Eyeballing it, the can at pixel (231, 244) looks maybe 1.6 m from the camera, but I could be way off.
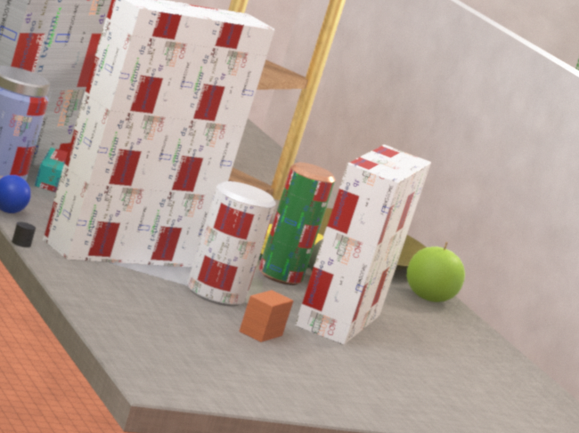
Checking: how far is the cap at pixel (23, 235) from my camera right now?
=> ~2.21 m
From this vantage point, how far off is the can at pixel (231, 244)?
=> ~2.2 m
